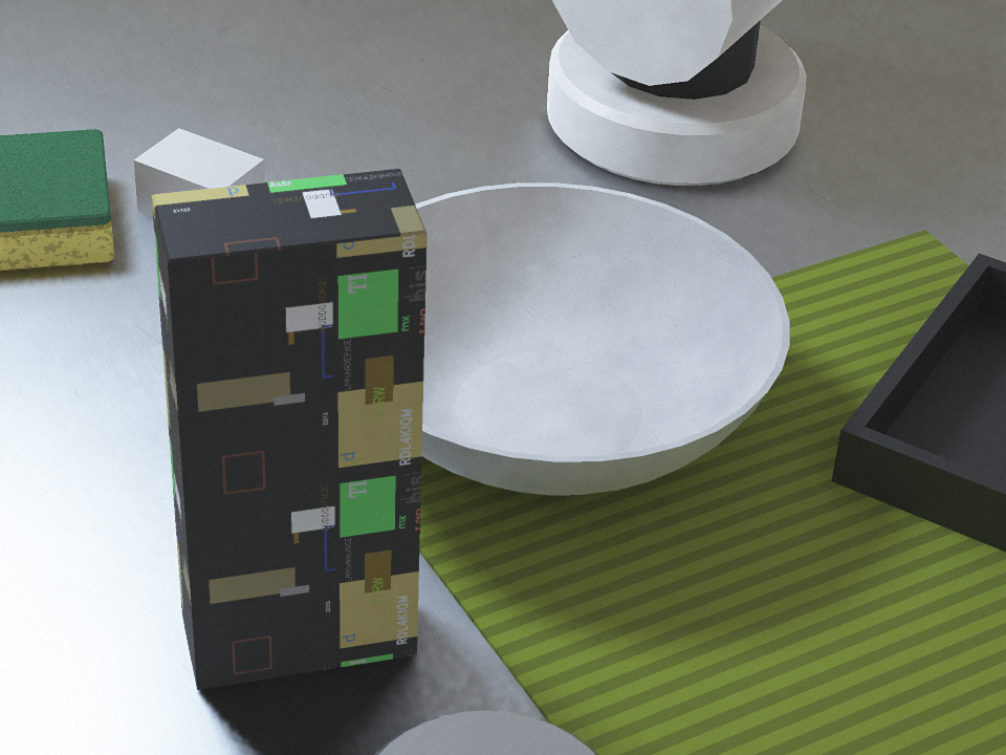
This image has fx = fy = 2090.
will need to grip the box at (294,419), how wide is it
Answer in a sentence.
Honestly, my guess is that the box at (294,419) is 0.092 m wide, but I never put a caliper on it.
The width across the box at (294,419) works out to 0.083 m.

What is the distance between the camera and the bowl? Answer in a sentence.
The bowl is at a depth of 0.902 m.

